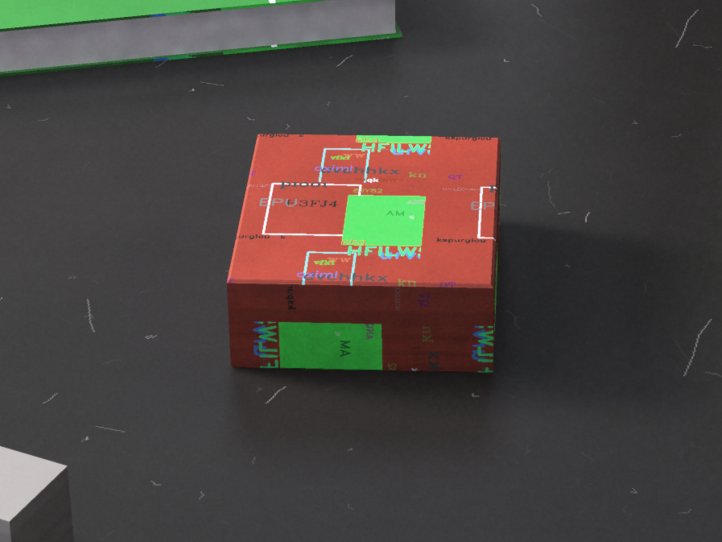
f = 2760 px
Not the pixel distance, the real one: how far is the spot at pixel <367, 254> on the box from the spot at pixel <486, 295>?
1.4 inches.
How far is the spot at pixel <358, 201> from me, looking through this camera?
30.4 inches.
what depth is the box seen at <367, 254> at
29.4 inches.
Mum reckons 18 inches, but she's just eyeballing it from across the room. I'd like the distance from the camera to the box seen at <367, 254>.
29.4 inches.
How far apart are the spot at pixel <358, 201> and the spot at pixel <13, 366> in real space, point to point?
4.2 inches.
